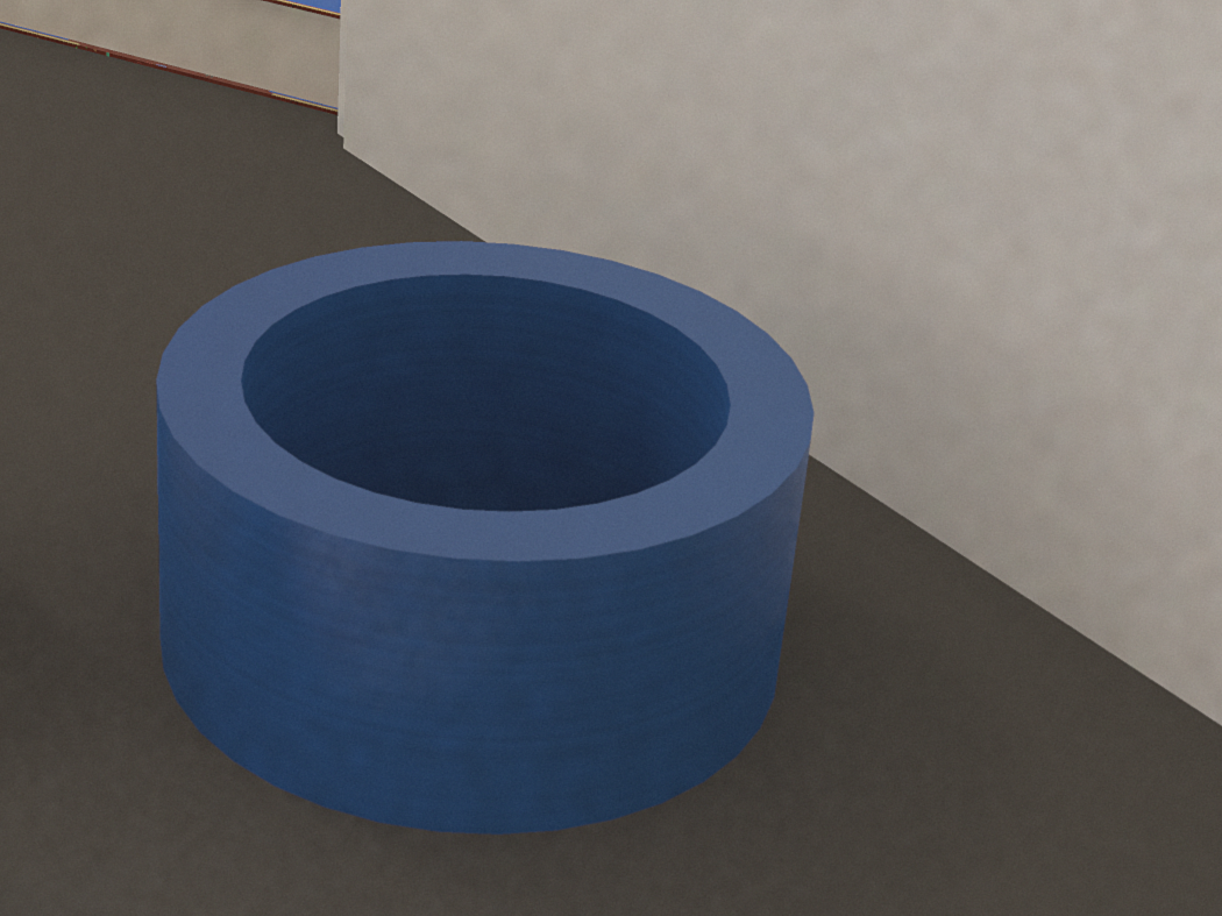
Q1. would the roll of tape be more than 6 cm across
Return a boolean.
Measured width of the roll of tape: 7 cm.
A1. true

